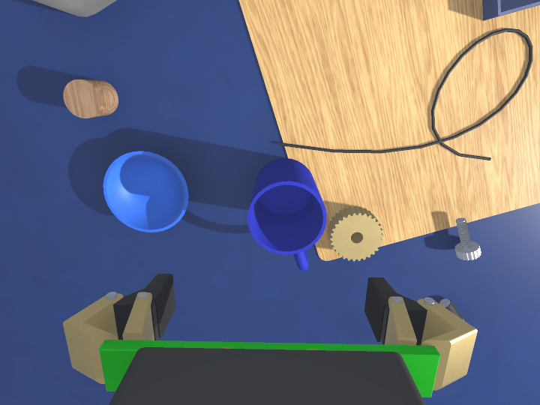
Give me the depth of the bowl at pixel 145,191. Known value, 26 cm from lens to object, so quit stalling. In camera coordinates, the bowl at pixel 145,191 has a depth of 26 cm.
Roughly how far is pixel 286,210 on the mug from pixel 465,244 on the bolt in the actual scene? Straight-line distance, pixel 286,210 on the mug to pixel 465,244 on the bolt: 14.2 cm.
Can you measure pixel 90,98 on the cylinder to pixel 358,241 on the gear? Taking depth into account, pixel 90,98 on the cylinder and pixel 358,241 on the gear are 21.4 cm apart.
